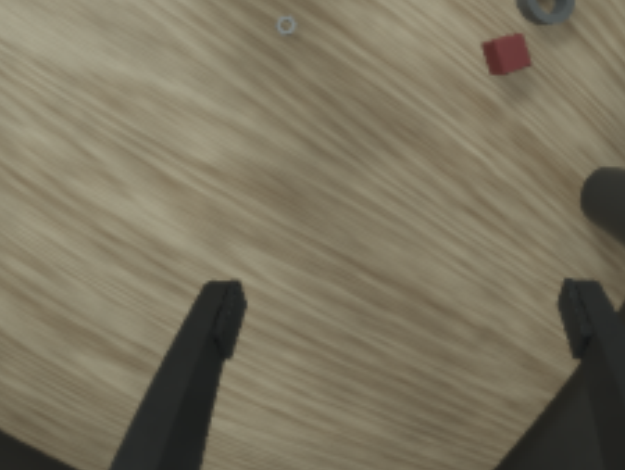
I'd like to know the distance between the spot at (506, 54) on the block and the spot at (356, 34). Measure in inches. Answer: 4.5in
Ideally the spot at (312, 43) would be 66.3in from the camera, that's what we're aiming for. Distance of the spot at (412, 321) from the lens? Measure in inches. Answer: 16.4in
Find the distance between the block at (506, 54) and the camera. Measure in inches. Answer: 12.8in
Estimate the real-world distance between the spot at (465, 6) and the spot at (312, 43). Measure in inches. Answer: 4.9in
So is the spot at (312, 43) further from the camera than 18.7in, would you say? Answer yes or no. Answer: no
